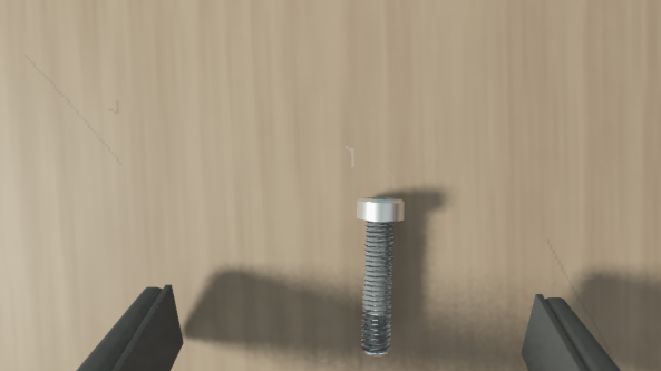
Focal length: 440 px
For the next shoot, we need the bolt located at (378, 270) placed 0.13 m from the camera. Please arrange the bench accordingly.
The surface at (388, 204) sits 0.081 m from the camera.
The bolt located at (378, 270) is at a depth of 0.084 m.
